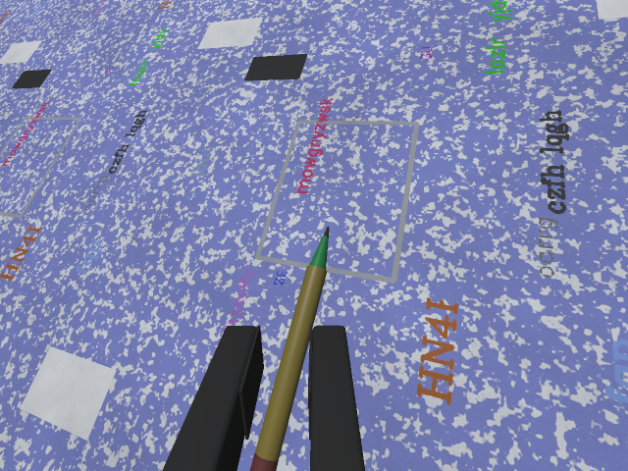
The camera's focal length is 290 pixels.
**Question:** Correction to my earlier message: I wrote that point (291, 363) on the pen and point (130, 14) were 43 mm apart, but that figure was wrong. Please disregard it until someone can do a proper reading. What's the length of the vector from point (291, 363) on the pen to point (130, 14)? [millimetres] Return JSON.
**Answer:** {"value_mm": 375}

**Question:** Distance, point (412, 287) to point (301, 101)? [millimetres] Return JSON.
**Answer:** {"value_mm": 139}

